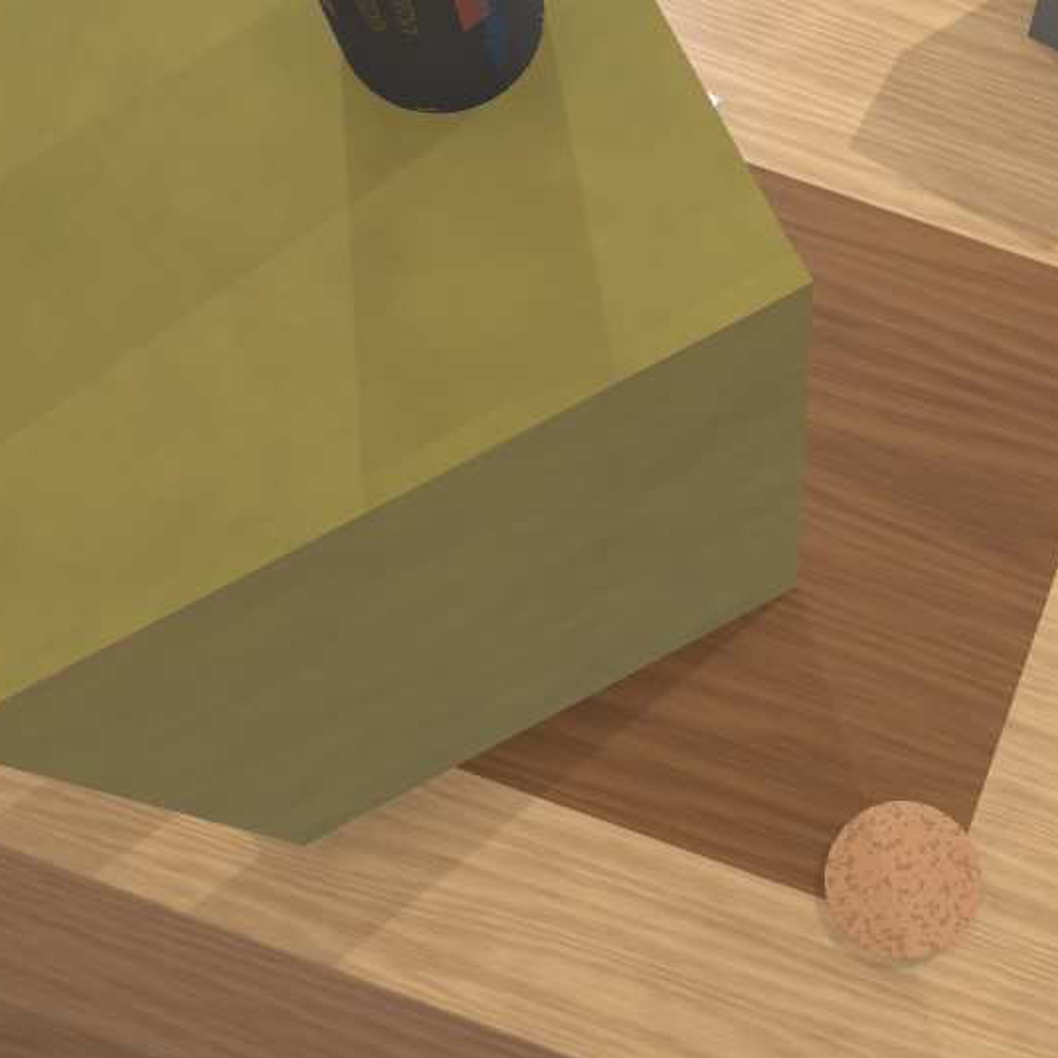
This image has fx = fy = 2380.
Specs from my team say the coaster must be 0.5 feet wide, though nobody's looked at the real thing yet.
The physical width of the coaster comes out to 0.3 feet.
